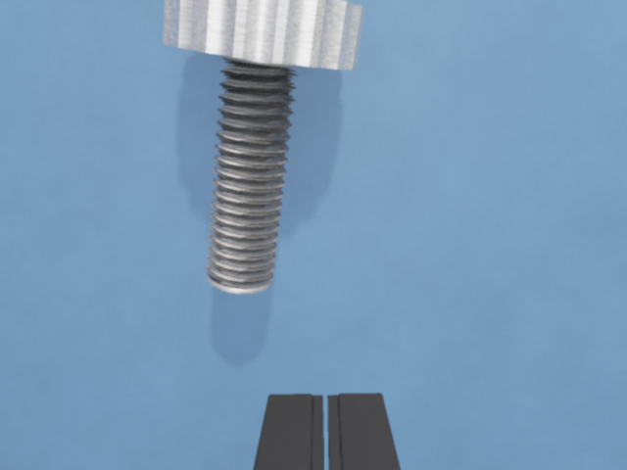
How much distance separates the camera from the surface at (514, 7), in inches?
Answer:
Approximately 6.1 in
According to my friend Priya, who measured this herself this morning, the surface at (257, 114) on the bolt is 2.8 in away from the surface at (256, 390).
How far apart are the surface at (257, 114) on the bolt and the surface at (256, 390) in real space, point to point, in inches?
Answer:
2.8 in
